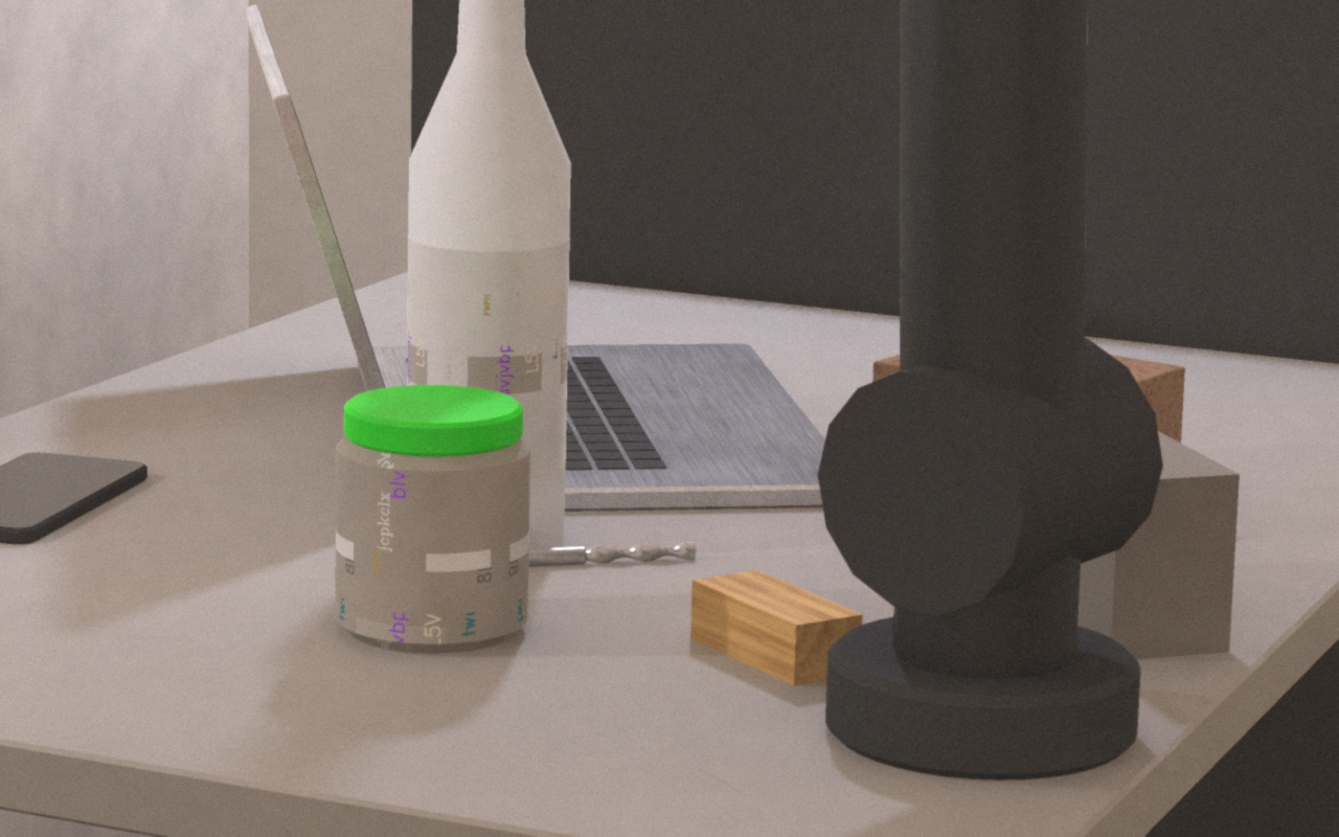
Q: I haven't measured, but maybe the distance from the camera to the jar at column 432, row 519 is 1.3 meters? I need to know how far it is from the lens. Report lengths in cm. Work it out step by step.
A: Actual span ~ 8.4 cm
Edge pixels: (336, 518), (528, 518)
Span in the image = 528 - 336 = 192 px
Focal length ~ 3880 px
Depth = focal length * actual span / span in the image = 3880 * 8.4 / 192 = 169.8 cm
